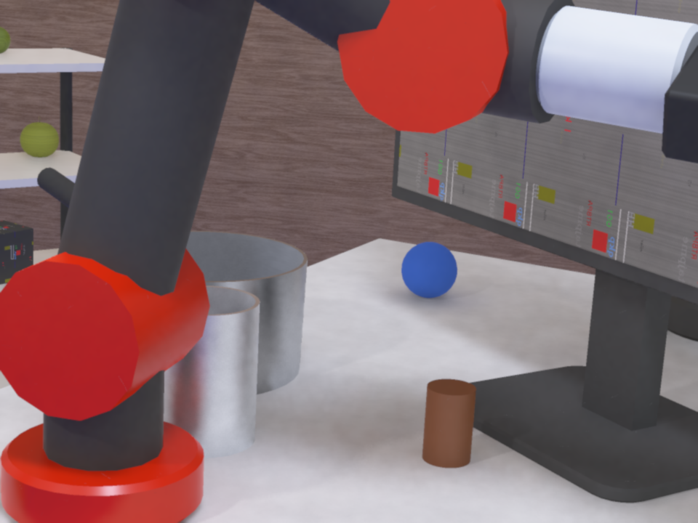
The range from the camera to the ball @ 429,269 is 129.4cm.
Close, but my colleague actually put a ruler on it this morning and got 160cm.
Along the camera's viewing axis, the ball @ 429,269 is 160cm out.
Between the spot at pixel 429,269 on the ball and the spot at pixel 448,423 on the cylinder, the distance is 50.7cm.
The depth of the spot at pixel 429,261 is 160.1cm.
